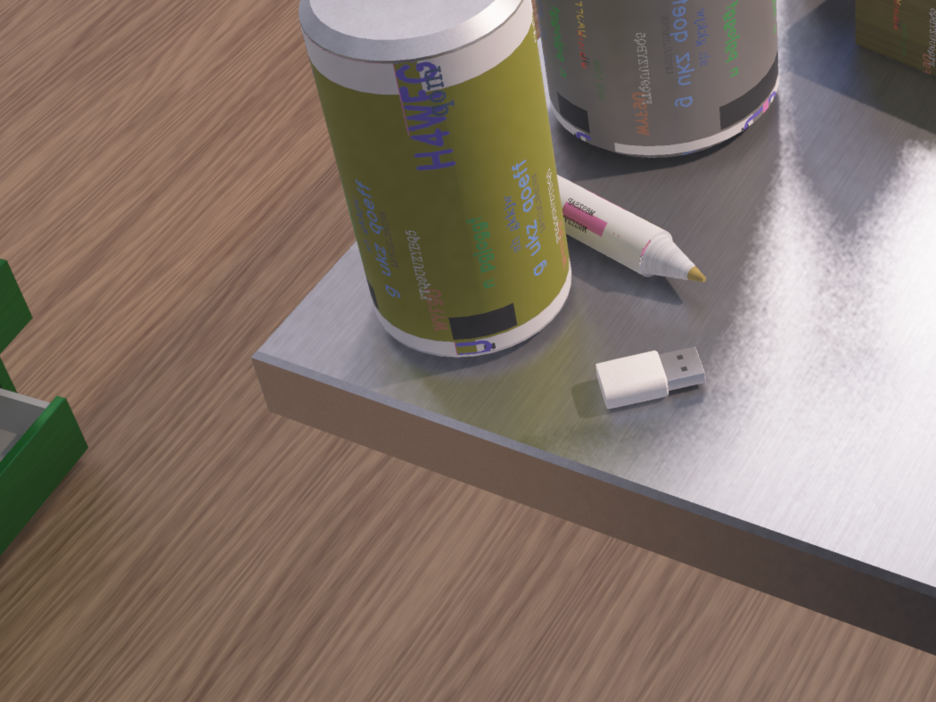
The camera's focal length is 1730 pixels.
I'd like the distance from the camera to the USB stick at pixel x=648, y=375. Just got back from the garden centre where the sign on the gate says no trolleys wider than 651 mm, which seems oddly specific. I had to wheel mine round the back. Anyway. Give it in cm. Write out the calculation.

True span ≈ 3.2 cm
Edges: (600, 386), (700, 364)
Apparent span = √((700 - 600)² + (386 - 364)²) = 102 px
Distance = focal length · true span / apparent span = 1730 · 3.2 / 102 = 54.3 cm
